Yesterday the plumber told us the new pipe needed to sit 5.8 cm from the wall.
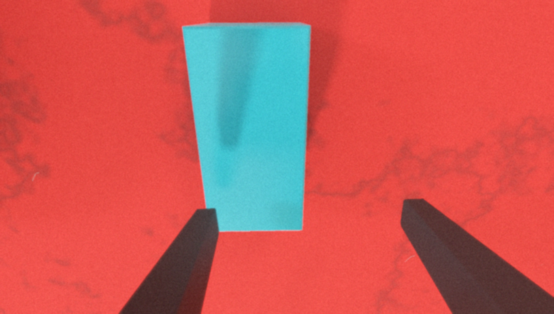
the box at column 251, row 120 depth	10.4 cm
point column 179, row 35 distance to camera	13 cm
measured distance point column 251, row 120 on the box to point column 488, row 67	11.8 cm
